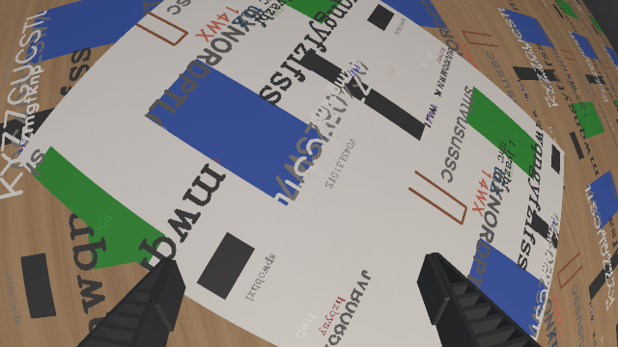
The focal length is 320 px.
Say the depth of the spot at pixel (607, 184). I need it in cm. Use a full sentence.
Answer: Seen from the camera, the spot at pixel (607, 184) lies at a depth of 22.5 cm.
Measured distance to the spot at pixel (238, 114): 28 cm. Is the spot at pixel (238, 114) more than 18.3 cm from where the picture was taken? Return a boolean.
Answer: True
